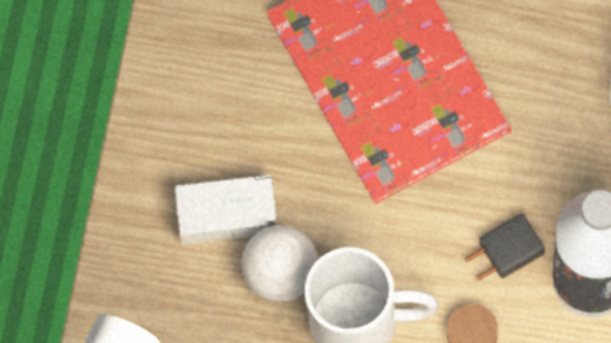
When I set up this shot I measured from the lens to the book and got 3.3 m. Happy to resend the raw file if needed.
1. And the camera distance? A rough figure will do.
3.3 m.
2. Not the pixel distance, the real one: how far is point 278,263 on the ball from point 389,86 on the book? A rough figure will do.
0.2 m.
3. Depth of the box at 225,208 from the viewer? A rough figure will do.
3.3 m.
